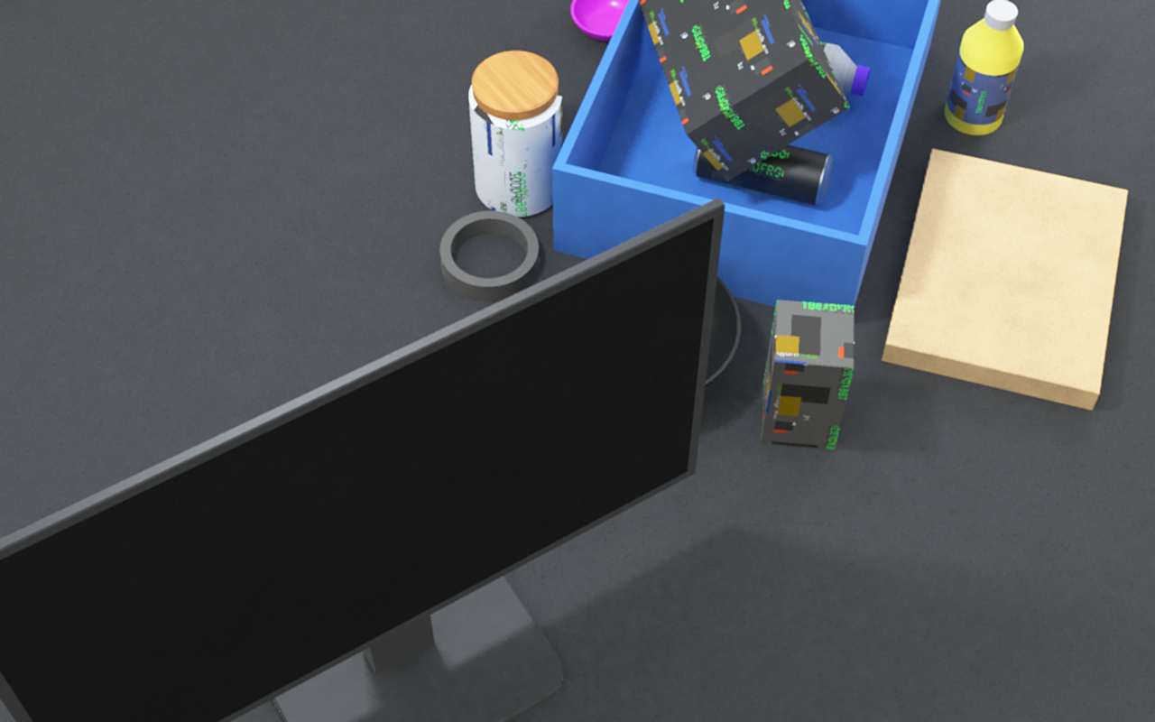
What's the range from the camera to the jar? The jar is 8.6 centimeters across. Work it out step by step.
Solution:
Physical span: about 8.6 cm (as stated)
Endpoints: (472, 133), (561, 133)
Span in pixels = 561 - 472 = 89 px
Focal length: about 1660 px
Distance = focal length * physical span / span in pixels = 1660 * 8.6 / 89 = 160.4 cm
